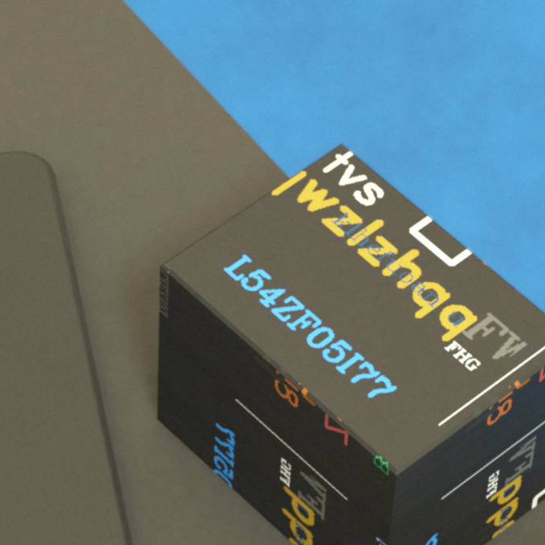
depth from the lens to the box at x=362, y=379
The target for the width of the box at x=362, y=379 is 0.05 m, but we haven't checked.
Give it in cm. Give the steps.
Physical size ≈ 10.1 cm
Edge pixels: (208, 233), (518, 518)
Apparent size = √((518 - 208)² + (518 - 233)²) = 421 px
Focal length ≈ 3520 px
Depth = focal length · physical size / apparent size = 3520 · 10.1 / 421 = 84.4 cm
